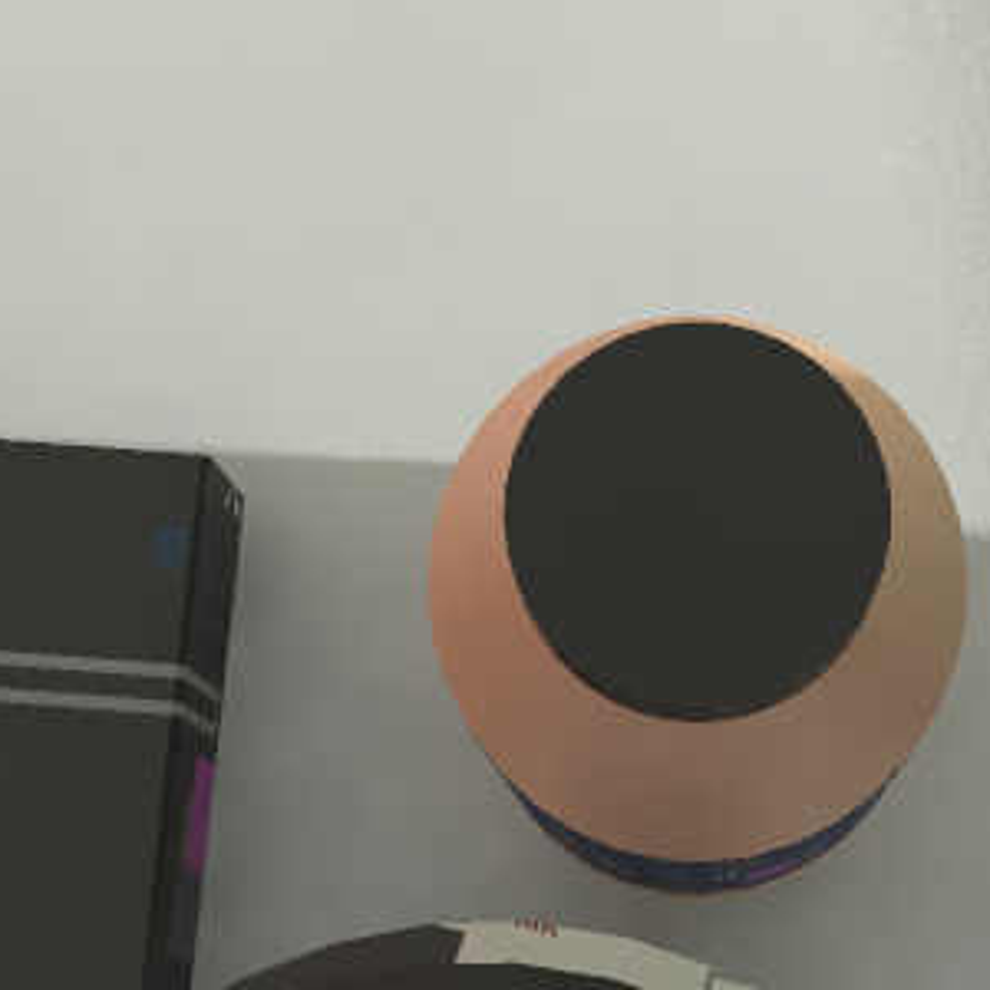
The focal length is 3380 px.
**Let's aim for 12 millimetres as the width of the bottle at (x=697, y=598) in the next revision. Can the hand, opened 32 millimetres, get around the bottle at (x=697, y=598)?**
No.

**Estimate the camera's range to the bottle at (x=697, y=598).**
Around 259 millimetres.

